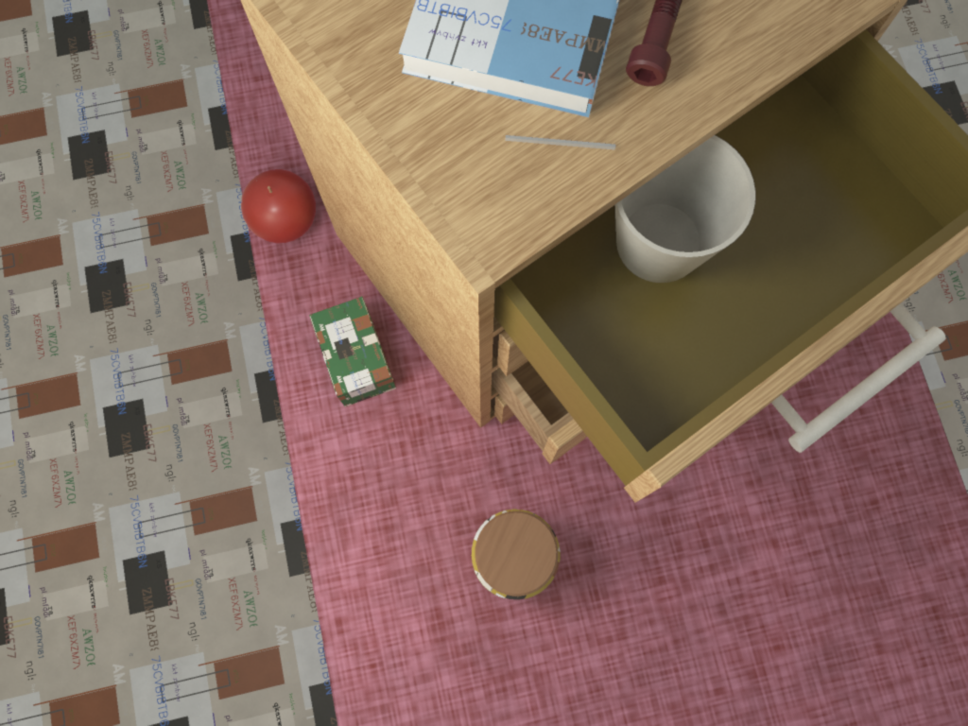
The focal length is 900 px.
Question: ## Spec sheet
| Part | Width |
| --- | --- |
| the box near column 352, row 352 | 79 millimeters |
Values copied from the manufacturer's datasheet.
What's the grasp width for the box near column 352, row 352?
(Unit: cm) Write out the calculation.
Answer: Real size ~ 7.9 cm, as given
No estimate is needed, so the answer is 7.9 cm.
